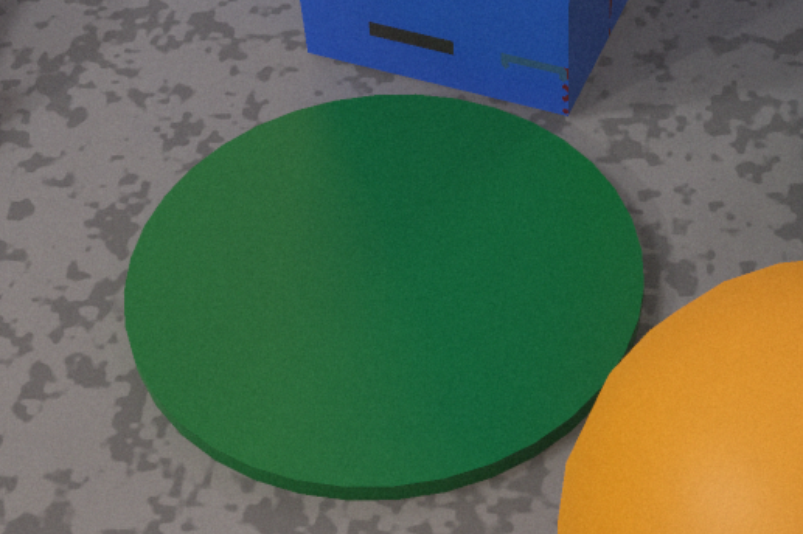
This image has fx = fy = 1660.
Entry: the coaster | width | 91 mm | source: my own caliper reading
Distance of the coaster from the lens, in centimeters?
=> 29.1
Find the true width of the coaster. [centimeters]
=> 9.1
